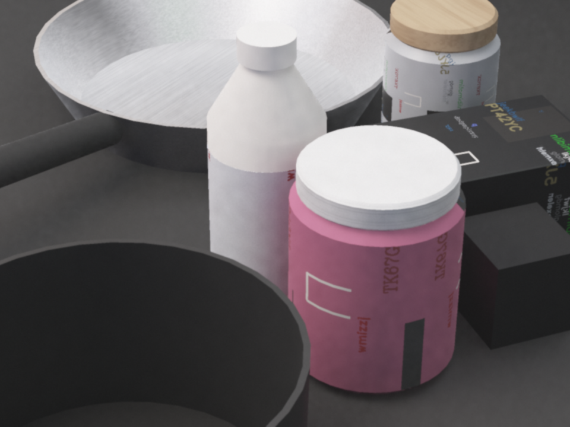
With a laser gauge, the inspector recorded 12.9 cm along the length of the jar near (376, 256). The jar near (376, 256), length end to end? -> 12.9 cm end to end.
